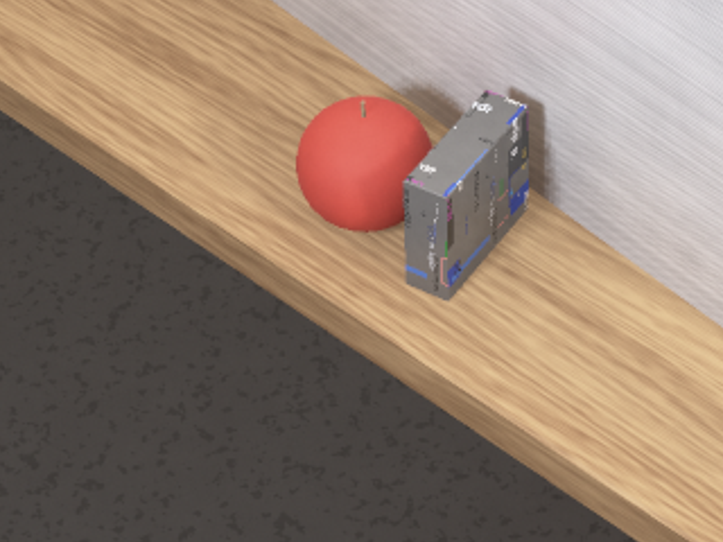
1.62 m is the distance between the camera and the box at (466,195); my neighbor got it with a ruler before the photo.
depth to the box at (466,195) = 1.62 m
